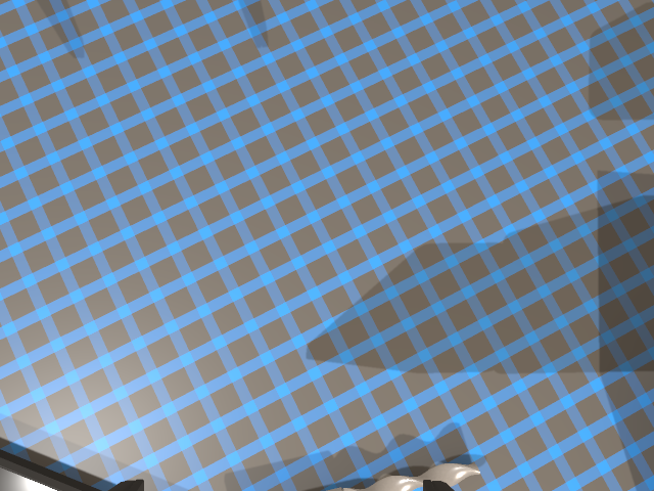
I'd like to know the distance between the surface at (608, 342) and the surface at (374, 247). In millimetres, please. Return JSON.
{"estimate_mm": 94}
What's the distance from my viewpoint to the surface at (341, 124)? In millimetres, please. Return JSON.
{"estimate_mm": 187}
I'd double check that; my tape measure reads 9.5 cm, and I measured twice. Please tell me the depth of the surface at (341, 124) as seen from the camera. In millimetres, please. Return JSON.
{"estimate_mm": 95}
